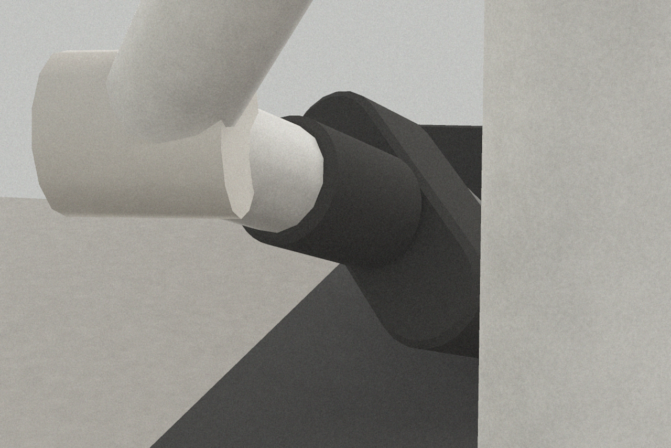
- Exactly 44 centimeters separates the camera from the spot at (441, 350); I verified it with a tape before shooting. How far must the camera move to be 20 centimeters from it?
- 24 centimeters.
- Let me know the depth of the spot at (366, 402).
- 75 centimeters.
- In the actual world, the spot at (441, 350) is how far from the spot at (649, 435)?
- 26 centimeters.
